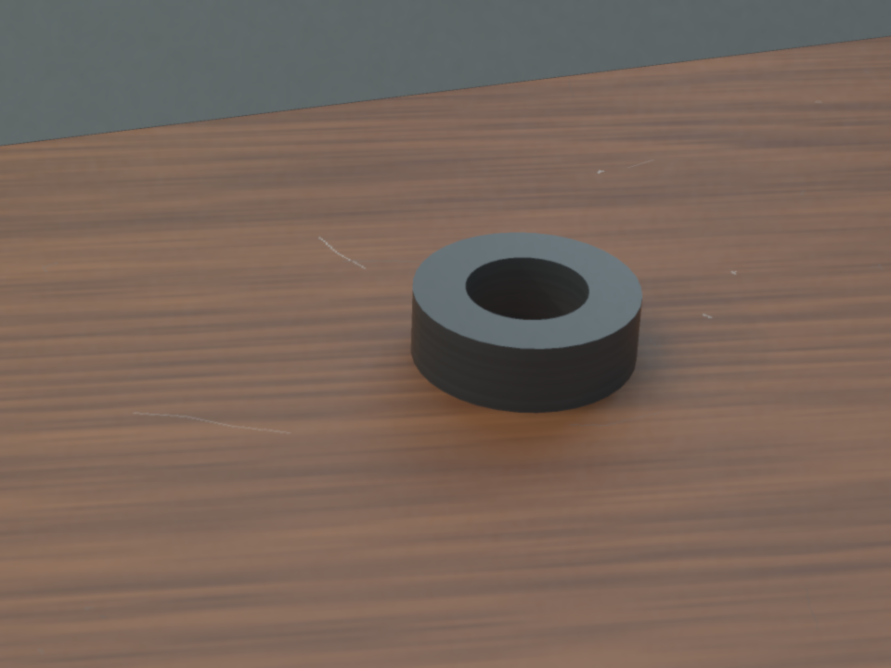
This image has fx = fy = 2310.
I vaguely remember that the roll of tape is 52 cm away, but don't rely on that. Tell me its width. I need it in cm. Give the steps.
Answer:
Depth ≈ 58.4 cm
Endpoints: (412, 317), (639, 328)
Span in the image = √((639 - 412)² + (328 - 317)²) = 227 px
Real span = depth × span in the image / focal length = 58.4 × 227 / 2310 = 5.7 cm
